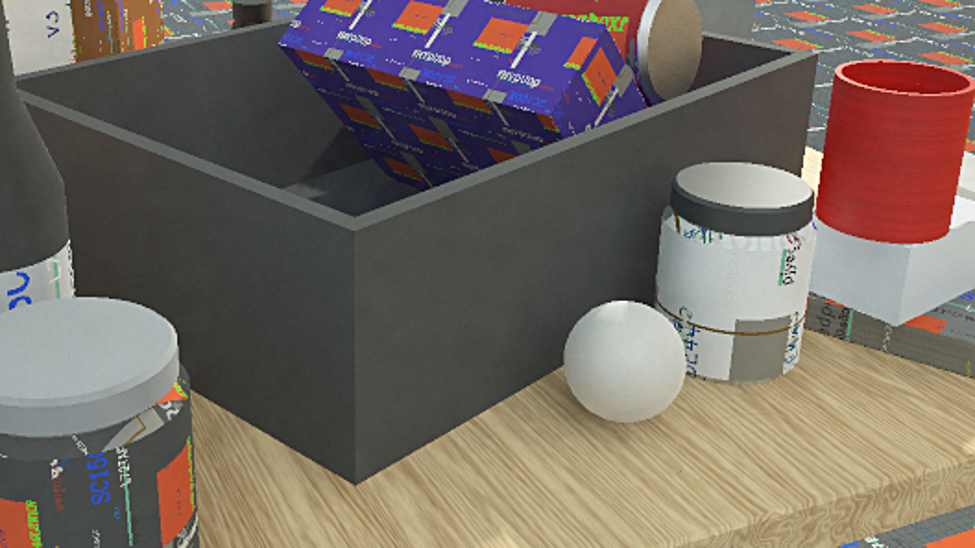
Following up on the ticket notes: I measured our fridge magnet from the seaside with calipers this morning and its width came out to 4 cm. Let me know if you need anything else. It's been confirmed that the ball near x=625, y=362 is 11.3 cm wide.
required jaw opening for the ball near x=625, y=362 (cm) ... 11.3
